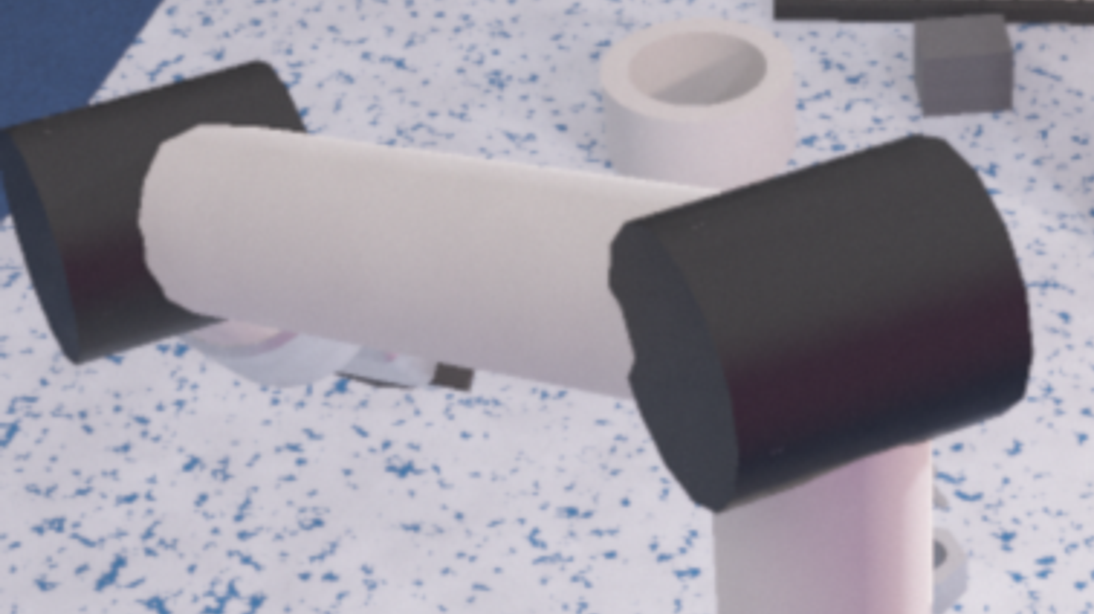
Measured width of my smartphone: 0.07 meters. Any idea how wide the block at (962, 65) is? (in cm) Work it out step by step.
Distance from the camera ≈ 178.3 cm
Edge pixels: (912, 70), (1010, 61)
Span in the image = √((1010 - 912)² + (70 - 61)²) = 98 px
Focal length ≈ 3230 px
Actual span = distance from the camera × span in the image / focal length = 178.3 × 98 / 3230 = 5.4 cm
